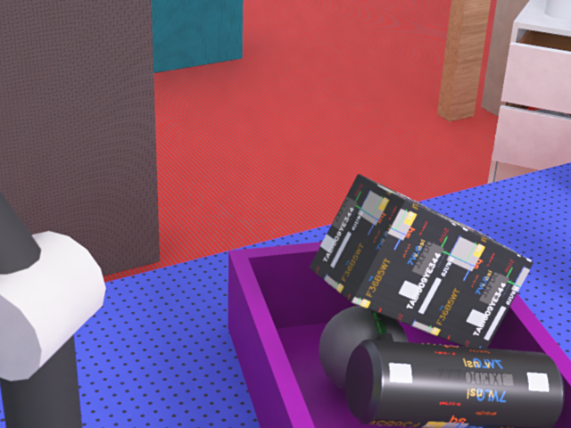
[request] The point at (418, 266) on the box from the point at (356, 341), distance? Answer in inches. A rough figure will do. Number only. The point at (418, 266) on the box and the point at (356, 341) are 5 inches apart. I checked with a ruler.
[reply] 5
